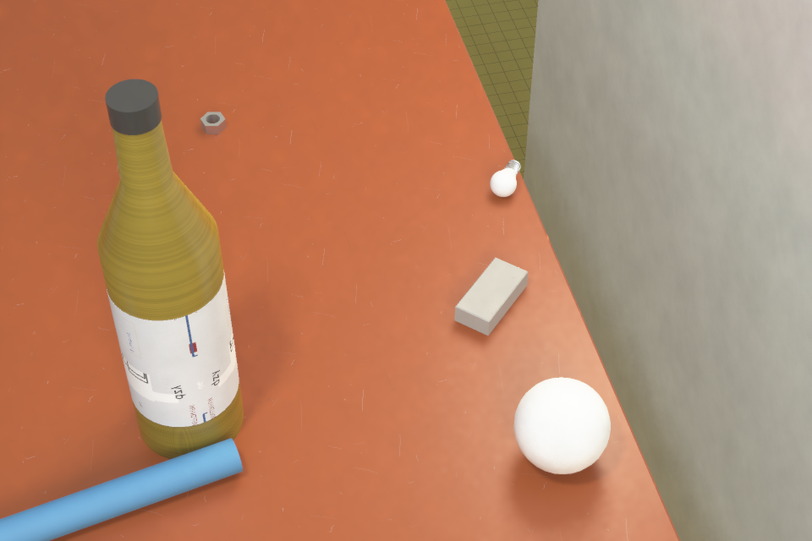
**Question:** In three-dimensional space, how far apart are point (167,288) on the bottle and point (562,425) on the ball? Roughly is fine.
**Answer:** 28 cm.

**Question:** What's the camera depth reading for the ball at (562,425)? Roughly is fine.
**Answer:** 93 cm.

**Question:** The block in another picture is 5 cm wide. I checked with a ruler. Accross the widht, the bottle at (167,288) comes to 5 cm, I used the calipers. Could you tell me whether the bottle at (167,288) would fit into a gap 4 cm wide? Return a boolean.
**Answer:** False

